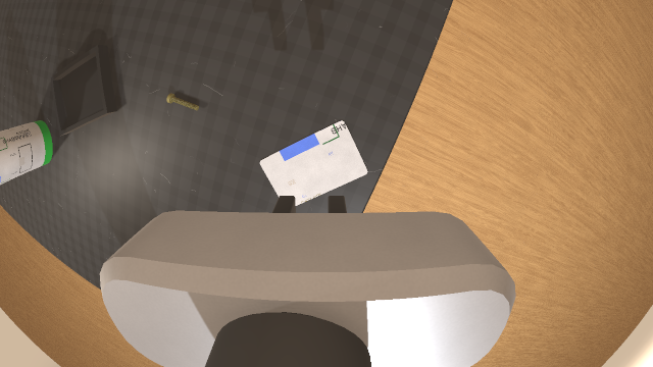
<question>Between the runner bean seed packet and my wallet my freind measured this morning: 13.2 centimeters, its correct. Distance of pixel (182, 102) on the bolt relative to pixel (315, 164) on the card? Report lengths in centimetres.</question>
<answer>about 14 centimeters</answer>
